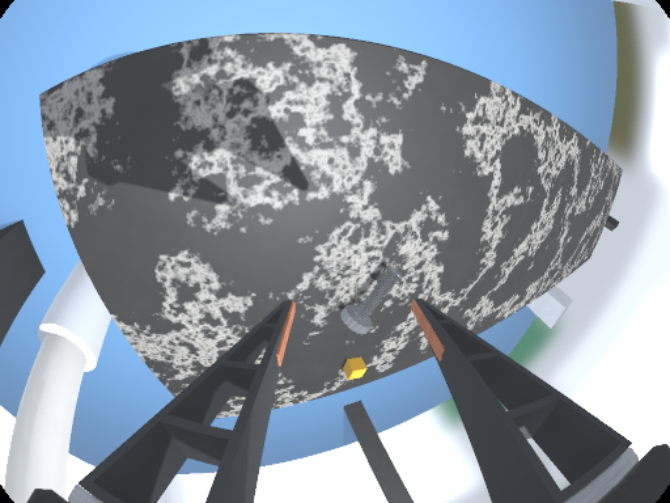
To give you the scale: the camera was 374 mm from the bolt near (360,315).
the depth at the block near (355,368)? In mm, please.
Roughly 475 mm
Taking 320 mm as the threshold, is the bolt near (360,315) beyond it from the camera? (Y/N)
Y
